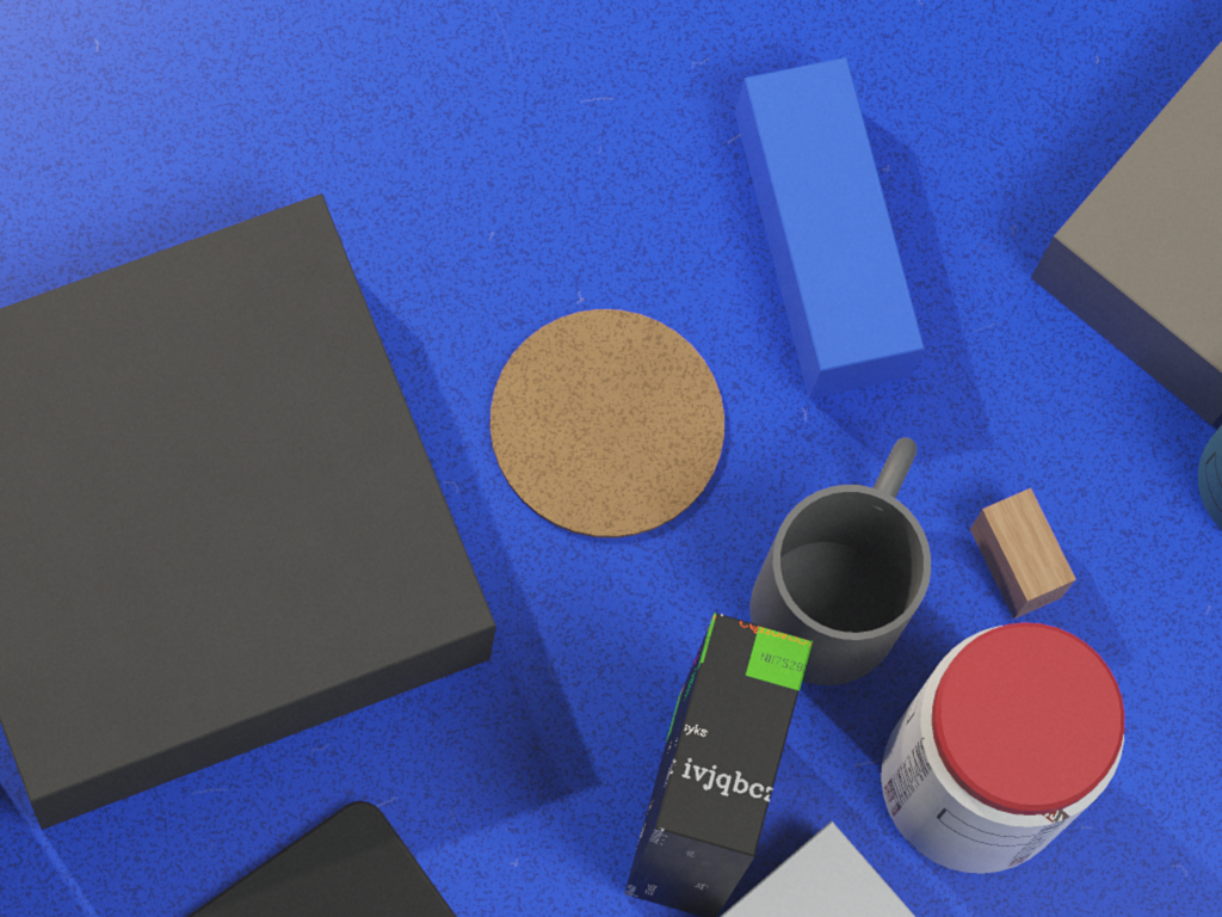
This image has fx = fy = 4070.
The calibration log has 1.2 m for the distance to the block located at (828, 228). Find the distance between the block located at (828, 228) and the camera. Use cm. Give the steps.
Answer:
Distance from the camera = 120.0 cm (as stated)
So the depth is 120.0 cm.
